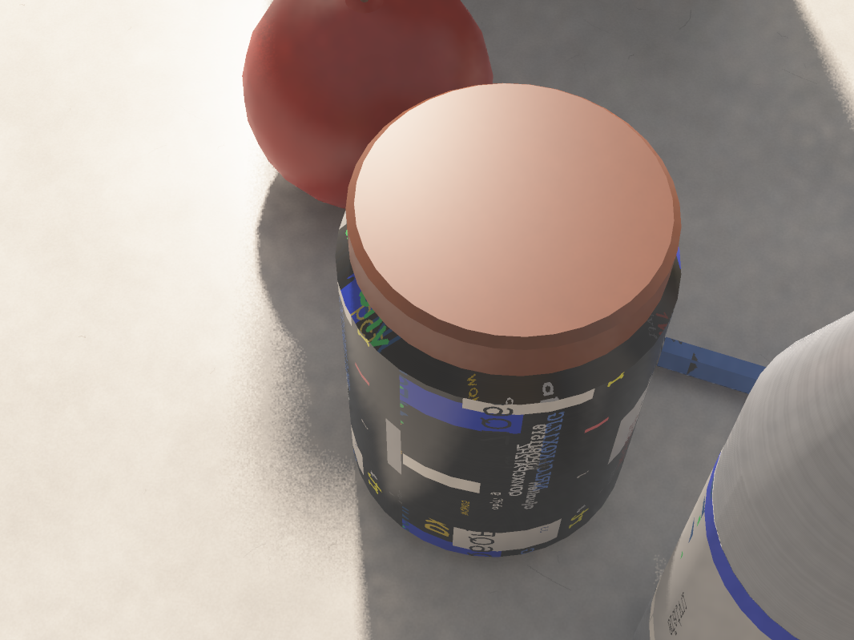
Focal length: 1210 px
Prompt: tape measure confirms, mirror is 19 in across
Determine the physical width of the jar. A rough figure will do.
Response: 3 in

